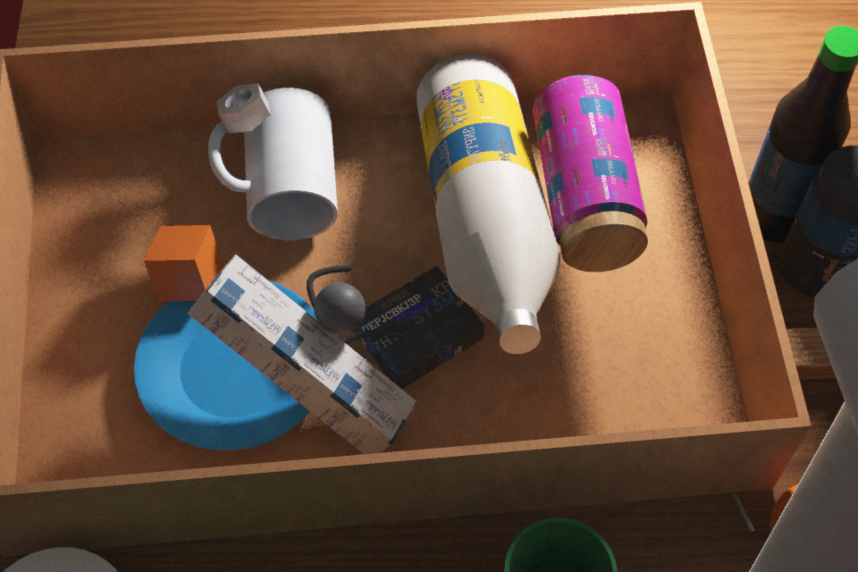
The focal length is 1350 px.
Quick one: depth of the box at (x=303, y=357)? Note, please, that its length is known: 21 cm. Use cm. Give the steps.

Physical span = 21.0 cm (given)
Edges: (211, 283), (398, 433)
Span in the image = √((398 − 211)² + (433 − 283)²) = 240 px
Depth = focal length × physical span ÷ span in the image = 1350 × 21.0 ÷ 240 = 118.1 cm
